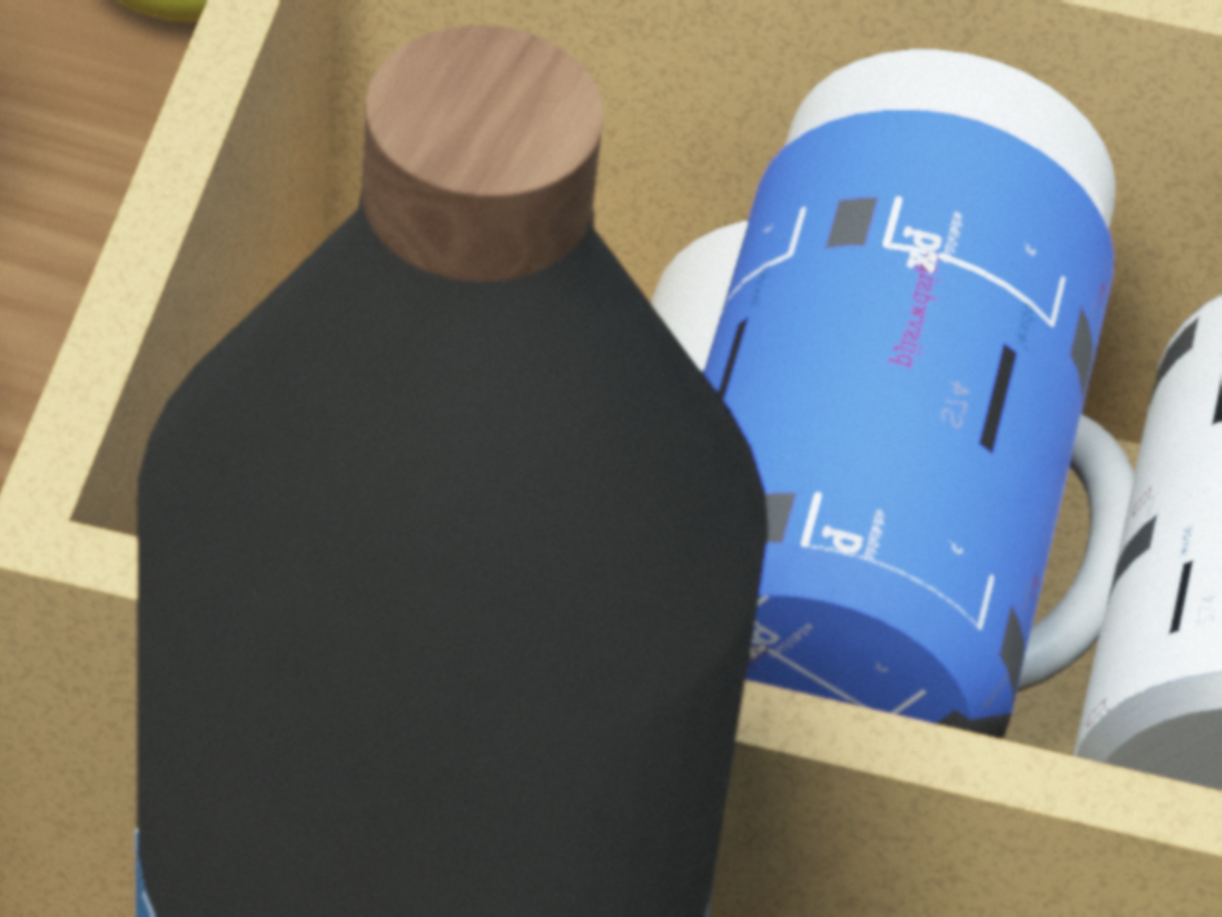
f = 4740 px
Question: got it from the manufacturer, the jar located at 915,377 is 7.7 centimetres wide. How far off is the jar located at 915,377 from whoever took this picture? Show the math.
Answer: Real size = 7.7 cm (from the question)
Endpoints: (714, 335), (1079, 419)
Apparent size = √((1079 - 714)² + (419 - 335)²) = 375 px
Distance from the camera = focal length × real size / apparent size = 4740 × 7.7 / 375 = 97.3 cm
